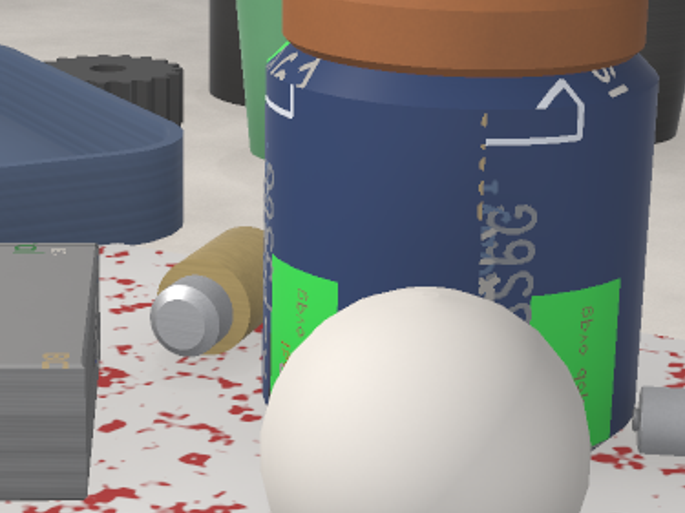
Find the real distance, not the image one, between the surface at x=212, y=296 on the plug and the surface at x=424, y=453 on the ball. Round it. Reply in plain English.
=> Around 15 cm.
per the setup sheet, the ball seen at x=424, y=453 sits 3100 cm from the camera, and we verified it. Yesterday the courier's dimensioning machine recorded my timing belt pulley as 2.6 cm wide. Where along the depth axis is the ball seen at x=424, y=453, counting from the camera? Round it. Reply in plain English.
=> 3100 cm can't be right. It looks like about 31 cm.
